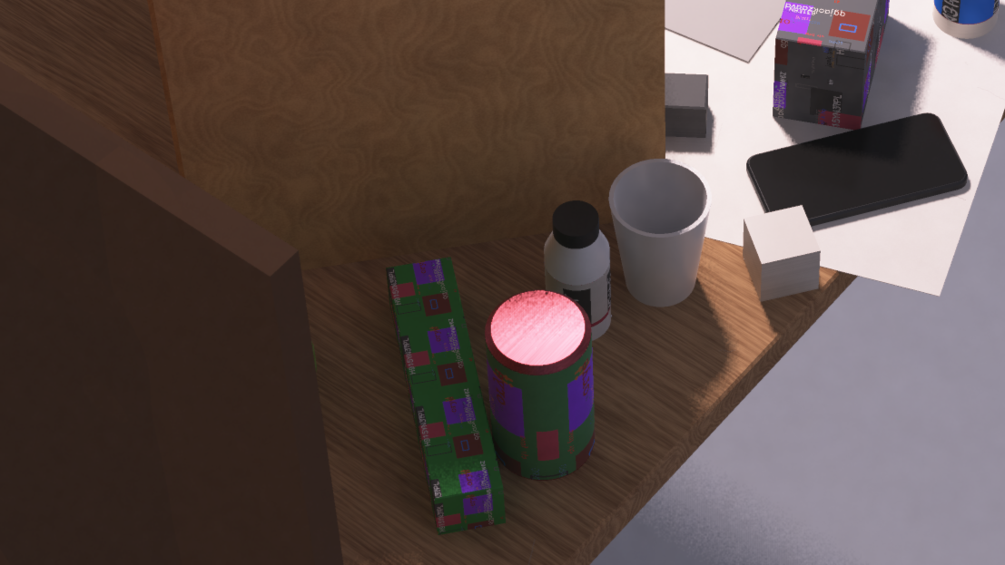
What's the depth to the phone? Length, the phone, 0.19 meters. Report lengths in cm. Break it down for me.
Physical size: about 19.0 cm (your figure)
Endpoints: (758, 196), (954, 147)
Size in pixels = sqrt((954 - 758)^2 + (196 - 147)^2) = 202 px
Focal length: about 3180 px
Depth = focal length * physical size / size in pixels = 3180 * 19.0 / 202 = 299.1 cm
